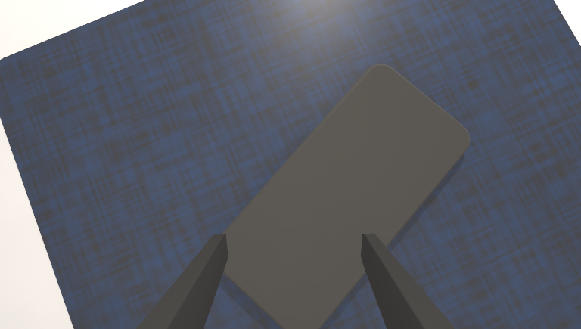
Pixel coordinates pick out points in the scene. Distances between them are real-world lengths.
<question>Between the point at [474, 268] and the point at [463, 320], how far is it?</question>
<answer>0.031 m</answer>
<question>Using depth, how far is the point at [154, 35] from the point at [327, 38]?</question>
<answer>0.114 m</answer>
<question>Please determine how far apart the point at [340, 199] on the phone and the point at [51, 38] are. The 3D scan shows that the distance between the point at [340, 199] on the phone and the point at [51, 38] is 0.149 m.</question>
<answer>0.149 m</answer>
